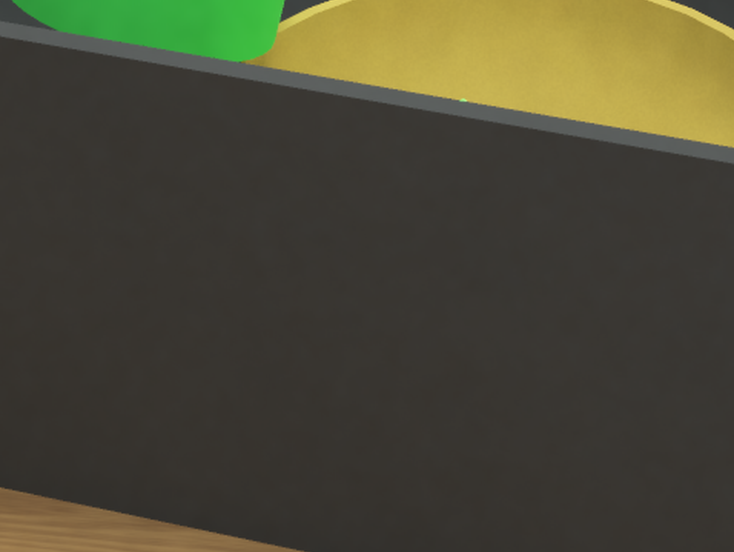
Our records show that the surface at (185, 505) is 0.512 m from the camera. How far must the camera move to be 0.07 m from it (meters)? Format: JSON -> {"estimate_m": 0.442}
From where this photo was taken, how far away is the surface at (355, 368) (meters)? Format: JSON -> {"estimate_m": 0.481}
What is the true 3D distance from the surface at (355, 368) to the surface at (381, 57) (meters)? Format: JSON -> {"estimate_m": 0.123}
